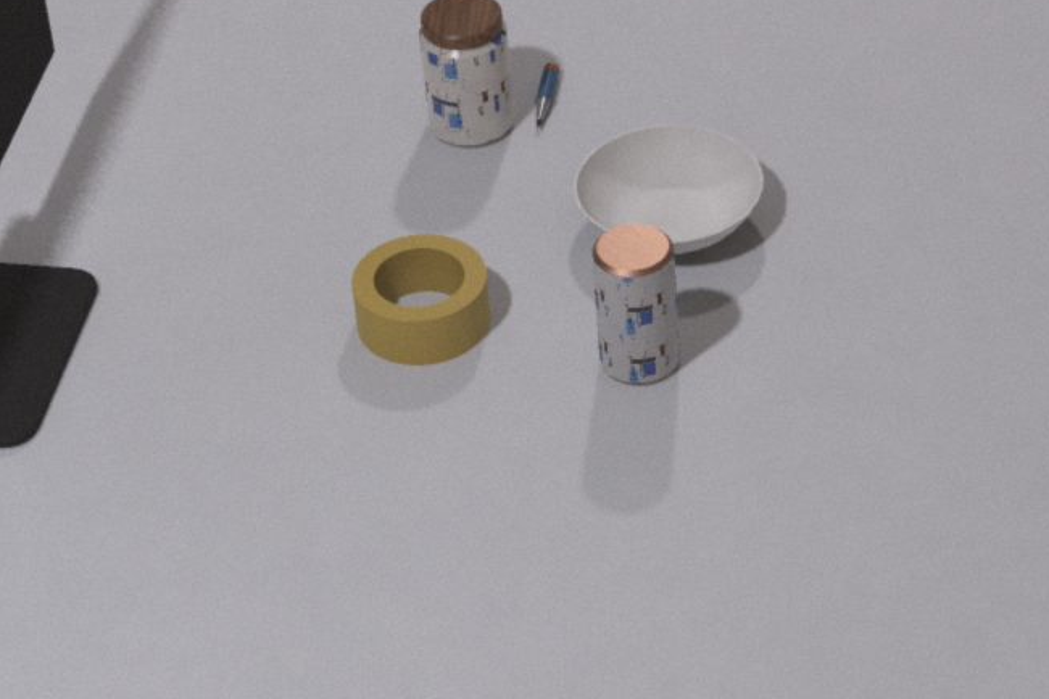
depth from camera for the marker 334 cm
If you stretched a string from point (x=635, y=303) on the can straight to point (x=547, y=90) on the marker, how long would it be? 40 cm
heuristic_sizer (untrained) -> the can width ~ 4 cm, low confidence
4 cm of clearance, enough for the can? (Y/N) N
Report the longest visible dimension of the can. 13 cm
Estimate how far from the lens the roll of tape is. 305 cm
